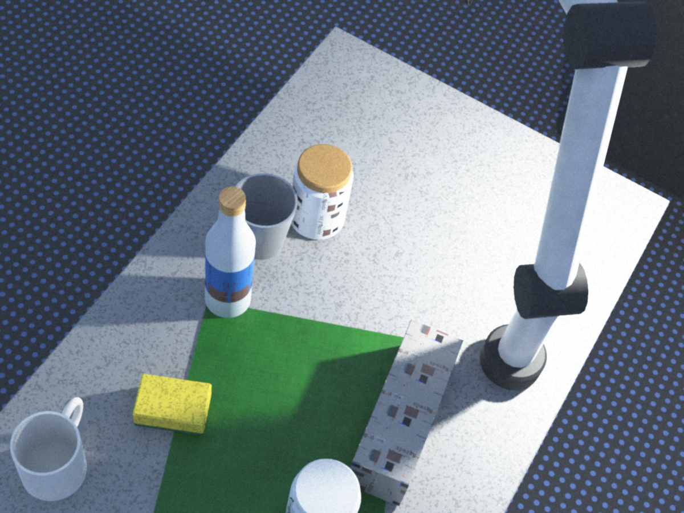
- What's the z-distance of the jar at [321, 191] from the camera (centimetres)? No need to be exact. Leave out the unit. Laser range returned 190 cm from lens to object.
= 190
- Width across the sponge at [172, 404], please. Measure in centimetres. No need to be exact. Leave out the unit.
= 12
